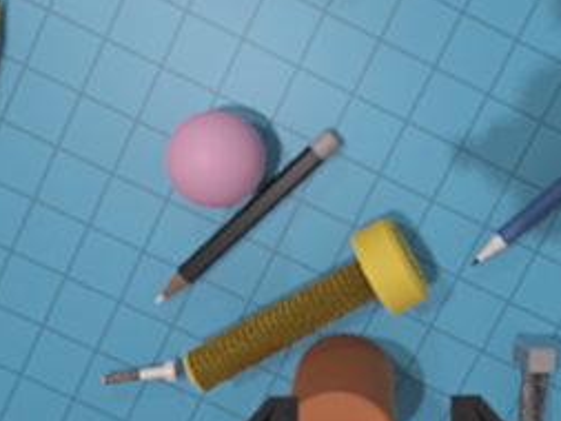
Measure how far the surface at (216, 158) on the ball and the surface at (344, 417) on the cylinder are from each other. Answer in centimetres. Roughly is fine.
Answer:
11 cm
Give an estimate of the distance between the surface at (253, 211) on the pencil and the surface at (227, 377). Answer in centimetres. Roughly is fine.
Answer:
7 cm
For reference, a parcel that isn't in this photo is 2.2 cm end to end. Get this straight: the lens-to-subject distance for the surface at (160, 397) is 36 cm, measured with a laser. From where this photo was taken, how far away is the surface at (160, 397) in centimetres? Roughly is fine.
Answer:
36 cm
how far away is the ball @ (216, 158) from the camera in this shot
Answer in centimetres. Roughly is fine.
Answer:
29 cm
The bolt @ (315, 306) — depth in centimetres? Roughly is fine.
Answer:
31 cm
